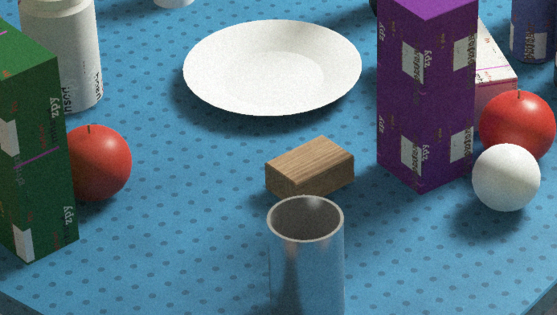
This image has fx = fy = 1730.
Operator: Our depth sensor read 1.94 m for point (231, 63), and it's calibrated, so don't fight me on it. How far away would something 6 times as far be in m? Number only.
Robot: 11.64
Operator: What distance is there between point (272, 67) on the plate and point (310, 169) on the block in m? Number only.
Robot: 0.24
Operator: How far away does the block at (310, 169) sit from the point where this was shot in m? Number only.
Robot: 1.72
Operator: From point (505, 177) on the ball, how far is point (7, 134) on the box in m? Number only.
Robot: 0.48
